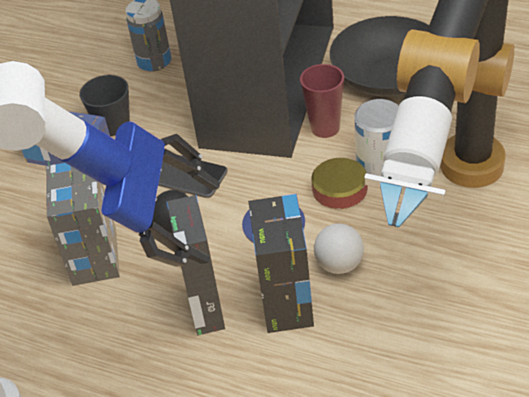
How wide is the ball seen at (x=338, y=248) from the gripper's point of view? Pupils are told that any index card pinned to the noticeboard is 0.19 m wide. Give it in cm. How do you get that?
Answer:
Distance ≈ 137.1 cm
Endpoints: (321, 231), (356, 266)
Size in pixels = √((356 − 321)² + (266 − 231)²) = 49 px
Focal length ≈ 990 px
Physical size = distance × size in pixels / focal length = 137.1 × 49 / 990 = 6.8 cm
